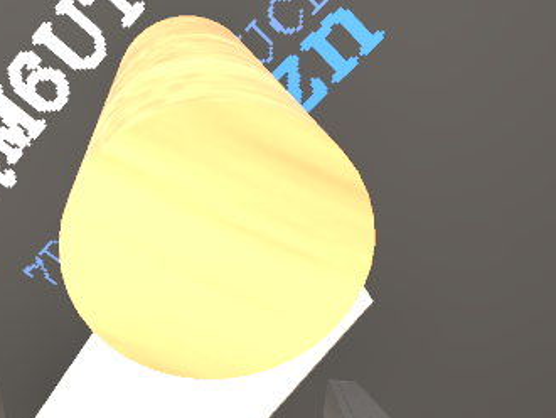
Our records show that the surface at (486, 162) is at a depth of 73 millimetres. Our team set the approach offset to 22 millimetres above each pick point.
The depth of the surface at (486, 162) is 73 millimetres.
